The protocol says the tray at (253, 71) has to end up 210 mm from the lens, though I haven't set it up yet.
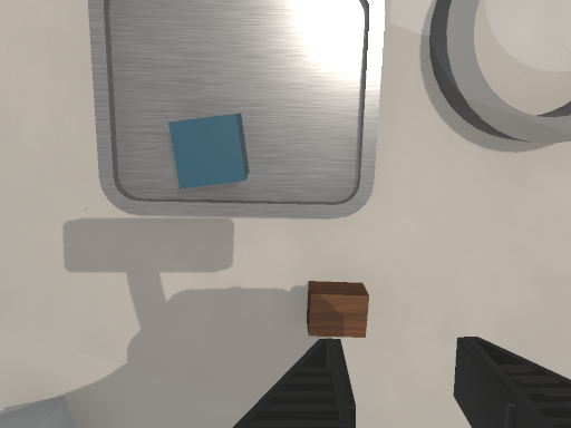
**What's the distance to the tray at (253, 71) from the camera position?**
The tray at (253, 71) is at a depth of 226 mm.

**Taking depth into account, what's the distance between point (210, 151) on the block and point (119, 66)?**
Measured in 3D, the distance from point (210, 151) on the block to point (119, 66) is 65 mm.

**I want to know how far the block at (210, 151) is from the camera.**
The camera sees the block at (210, 151) at a depth of 205 mm.

